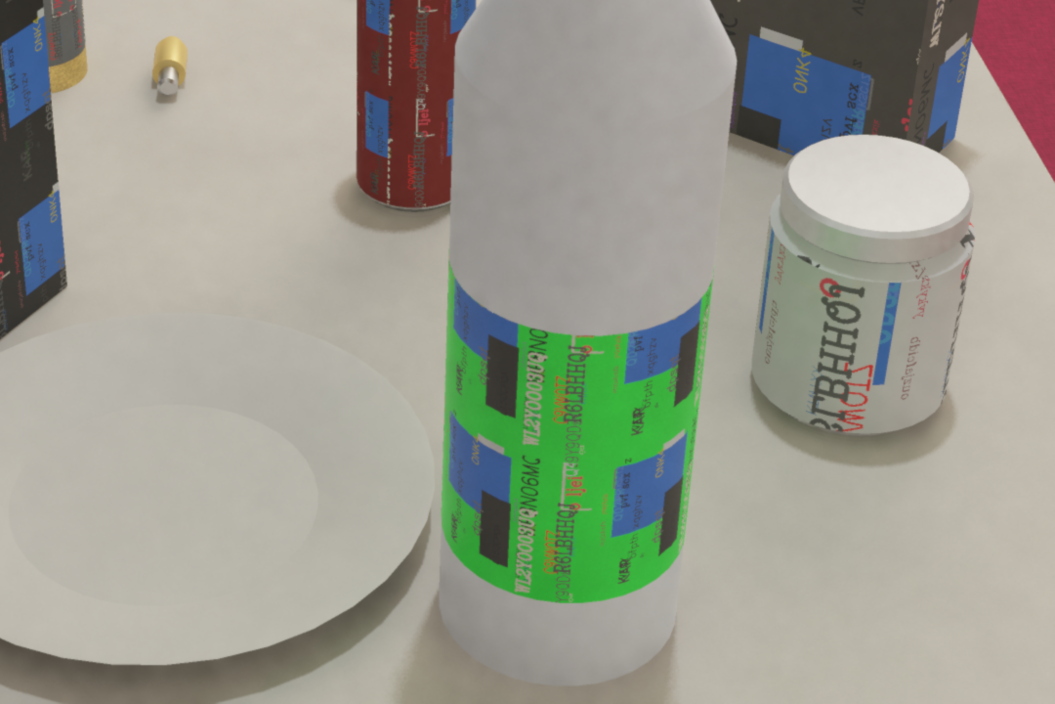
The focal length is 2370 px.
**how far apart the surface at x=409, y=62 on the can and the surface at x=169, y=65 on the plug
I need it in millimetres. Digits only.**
177

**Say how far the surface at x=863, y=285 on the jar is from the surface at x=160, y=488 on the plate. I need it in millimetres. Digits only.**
283

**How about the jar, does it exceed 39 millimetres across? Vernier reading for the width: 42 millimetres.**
Yes.

